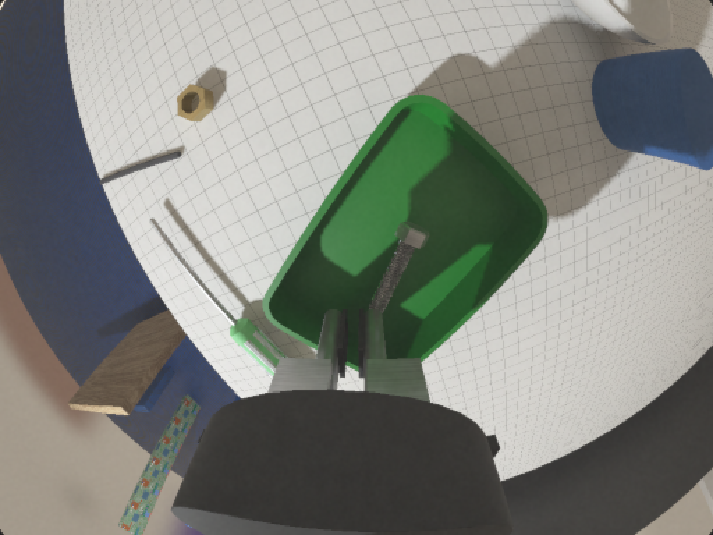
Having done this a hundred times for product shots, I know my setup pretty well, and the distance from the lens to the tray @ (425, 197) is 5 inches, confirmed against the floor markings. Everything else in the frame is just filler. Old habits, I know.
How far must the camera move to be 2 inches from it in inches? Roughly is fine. 3 inches
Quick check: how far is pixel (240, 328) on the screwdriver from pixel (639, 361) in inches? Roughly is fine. 16 inches
